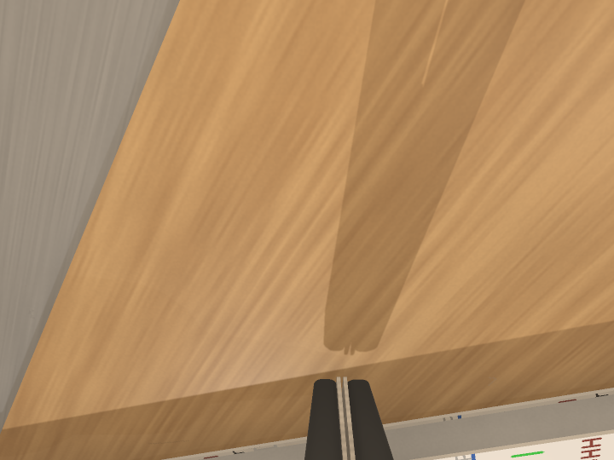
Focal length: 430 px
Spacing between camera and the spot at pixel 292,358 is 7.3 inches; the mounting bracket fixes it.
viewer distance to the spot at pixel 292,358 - 7.3 inches
